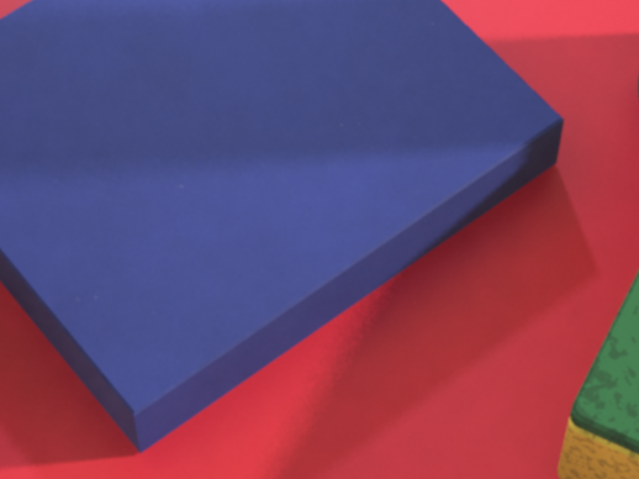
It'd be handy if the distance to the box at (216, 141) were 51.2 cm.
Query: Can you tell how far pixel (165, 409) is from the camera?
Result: 54.6 cm
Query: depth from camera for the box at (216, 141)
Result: 57.8 cm
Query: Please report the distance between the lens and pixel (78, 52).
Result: 59.4 cm
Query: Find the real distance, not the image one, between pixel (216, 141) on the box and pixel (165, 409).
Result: 8 cm
